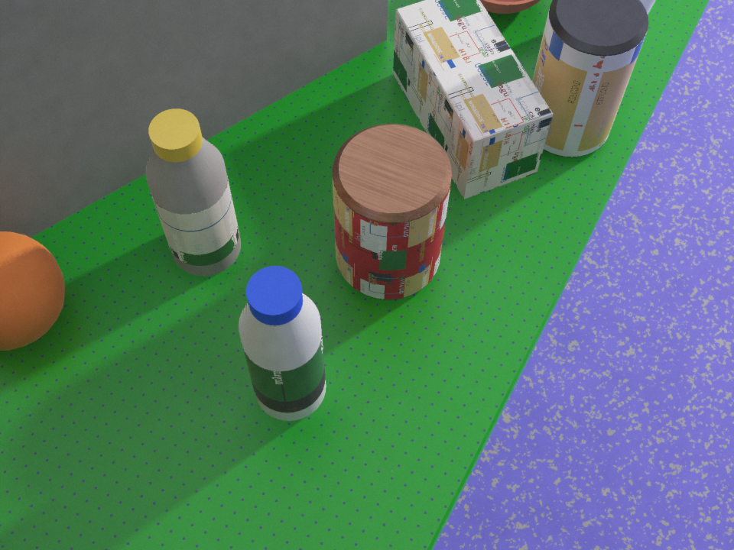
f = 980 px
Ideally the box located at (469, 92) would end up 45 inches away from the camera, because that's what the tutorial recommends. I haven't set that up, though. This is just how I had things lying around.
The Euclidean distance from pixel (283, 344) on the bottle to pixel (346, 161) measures 5 inches.
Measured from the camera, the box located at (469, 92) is 27 inches away.
